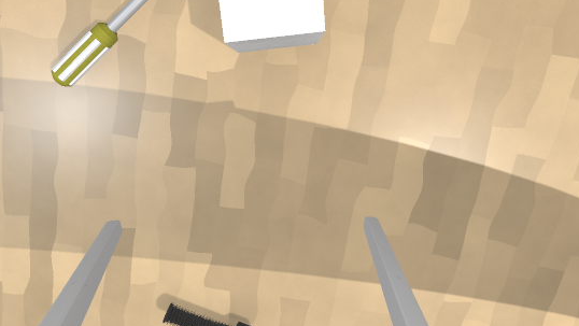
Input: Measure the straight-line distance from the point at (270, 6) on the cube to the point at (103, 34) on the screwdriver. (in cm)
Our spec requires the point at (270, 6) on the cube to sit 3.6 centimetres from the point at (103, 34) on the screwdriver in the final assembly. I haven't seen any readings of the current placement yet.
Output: 11.8 centimetres.
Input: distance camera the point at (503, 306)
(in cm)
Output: 28.4 centimetres.
